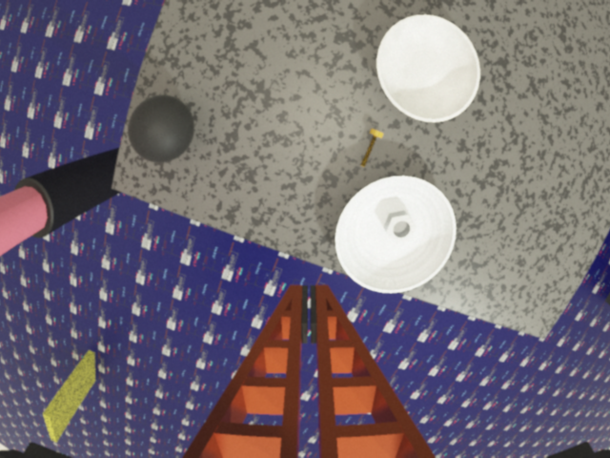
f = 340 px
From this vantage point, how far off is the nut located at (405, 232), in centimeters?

38.8

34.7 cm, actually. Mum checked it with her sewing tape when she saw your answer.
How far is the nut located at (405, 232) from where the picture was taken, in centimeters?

34.7

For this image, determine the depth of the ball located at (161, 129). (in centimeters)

26.4

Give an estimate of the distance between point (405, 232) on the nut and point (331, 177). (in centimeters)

9.6

